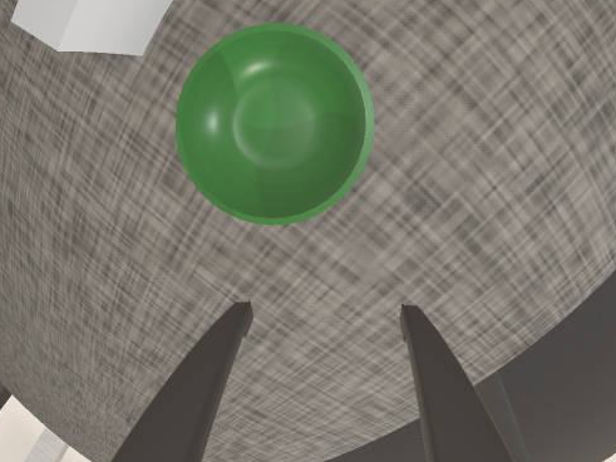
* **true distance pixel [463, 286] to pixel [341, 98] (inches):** 4.5
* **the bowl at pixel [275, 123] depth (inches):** 5
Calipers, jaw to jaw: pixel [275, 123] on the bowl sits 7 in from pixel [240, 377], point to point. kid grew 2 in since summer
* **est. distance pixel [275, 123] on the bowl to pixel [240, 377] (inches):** 7
